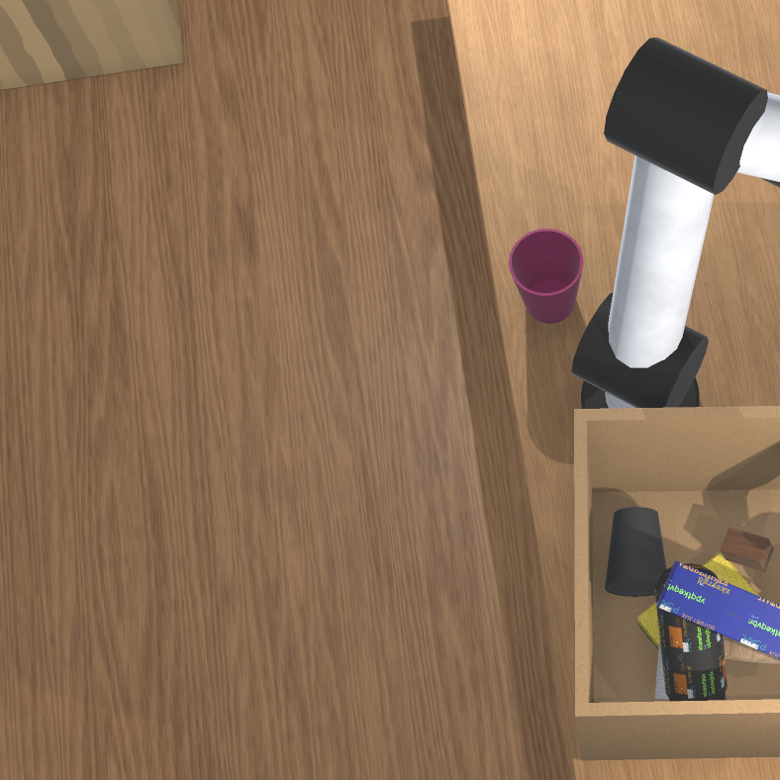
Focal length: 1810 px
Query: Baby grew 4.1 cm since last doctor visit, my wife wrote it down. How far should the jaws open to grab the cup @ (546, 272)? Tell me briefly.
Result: My estimate is 8 cm.
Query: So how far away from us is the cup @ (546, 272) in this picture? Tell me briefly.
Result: 203 cm or so.
